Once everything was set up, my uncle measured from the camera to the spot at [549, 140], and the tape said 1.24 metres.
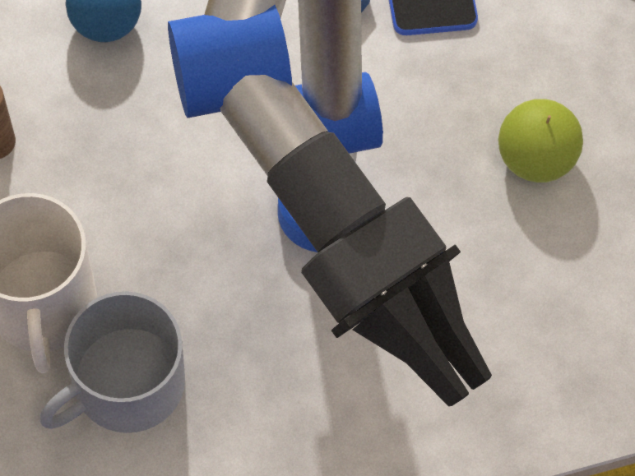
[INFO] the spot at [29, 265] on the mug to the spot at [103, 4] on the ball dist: 0.22 metres
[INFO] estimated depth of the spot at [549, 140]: 1.24 metres
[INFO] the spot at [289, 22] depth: 1.34 metres
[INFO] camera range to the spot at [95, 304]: 1.16 metres
